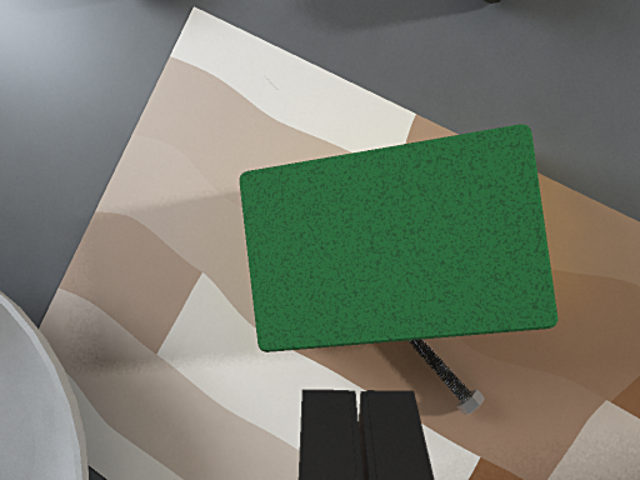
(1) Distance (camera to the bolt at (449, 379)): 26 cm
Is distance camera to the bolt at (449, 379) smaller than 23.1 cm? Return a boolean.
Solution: False
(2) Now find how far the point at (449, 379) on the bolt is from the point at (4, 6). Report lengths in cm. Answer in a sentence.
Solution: The vector from the point at (449, 379) on the bolt to the point at (4, 6) has a length of 33.6 cm.
